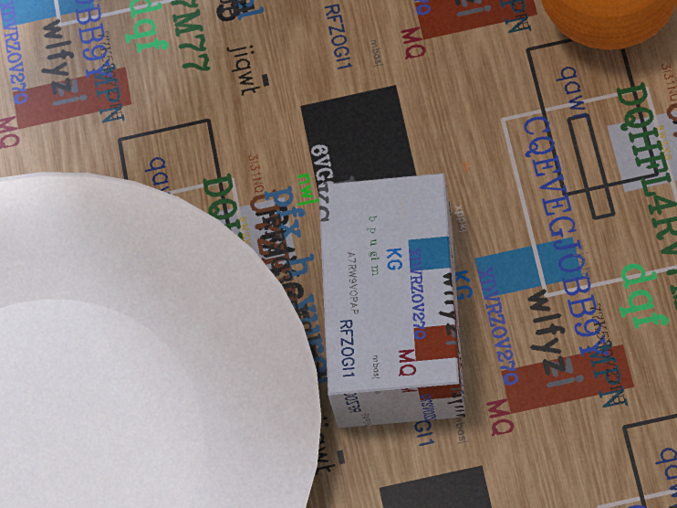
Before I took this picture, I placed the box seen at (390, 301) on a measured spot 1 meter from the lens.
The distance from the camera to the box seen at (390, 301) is 1 meter.
